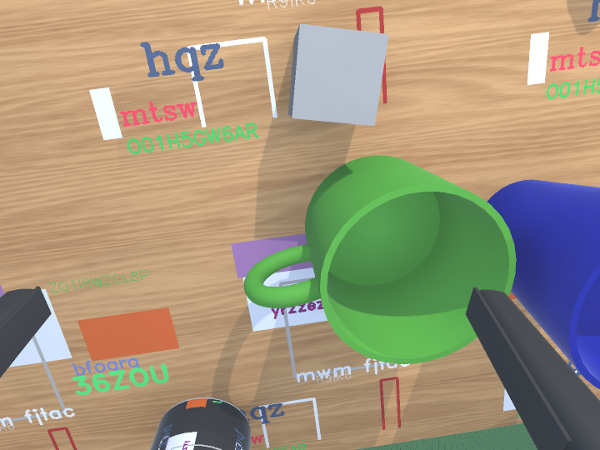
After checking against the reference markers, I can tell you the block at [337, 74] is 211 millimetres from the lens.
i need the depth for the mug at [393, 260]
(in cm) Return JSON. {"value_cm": 30}
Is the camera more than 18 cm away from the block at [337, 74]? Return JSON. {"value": true}
